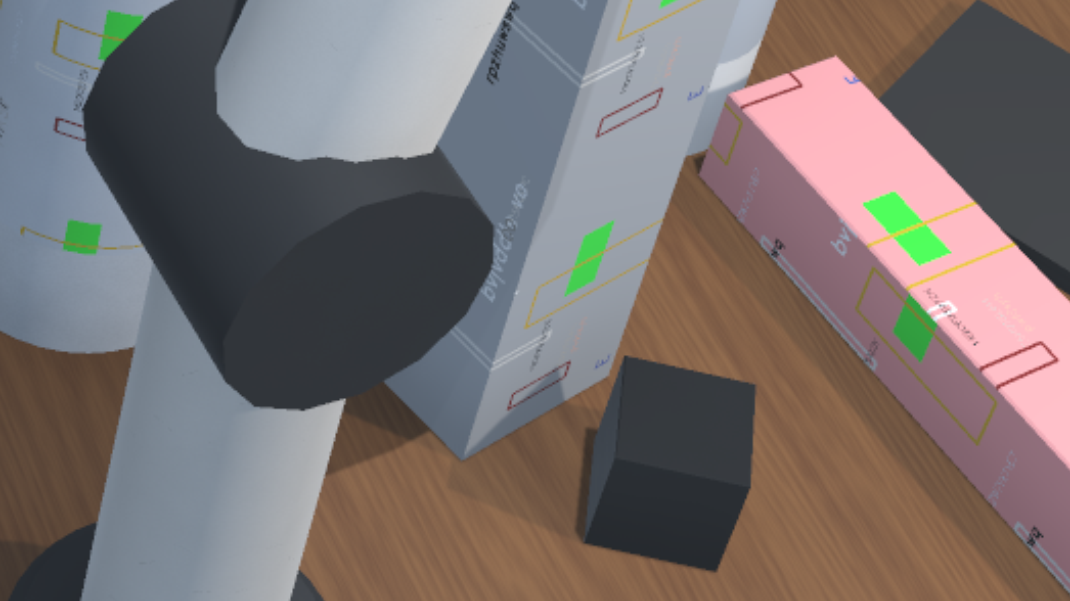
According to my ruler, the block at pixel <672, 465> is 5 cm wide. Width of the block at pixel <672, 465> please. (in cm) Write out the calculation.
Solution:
Actual size = 5.0 cm, as given
Answer: 5.0 cm
